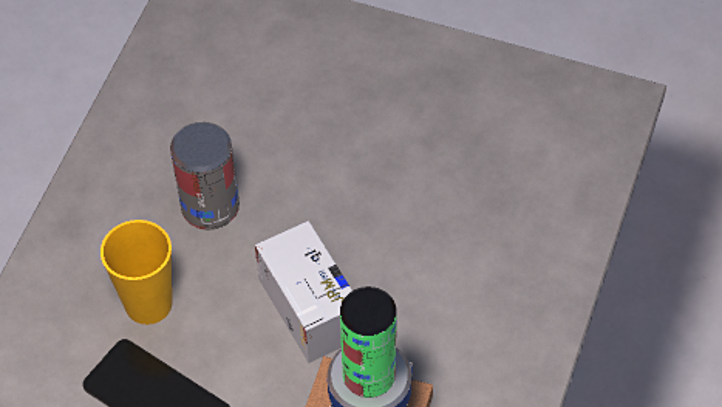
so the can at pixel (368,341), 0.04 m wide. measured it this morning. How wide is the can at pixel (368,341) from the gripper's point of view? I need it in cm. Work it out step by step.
Actual size ≈ 4.0 cm (given)
No estimate is needed, so the answer is 4.0 cm.
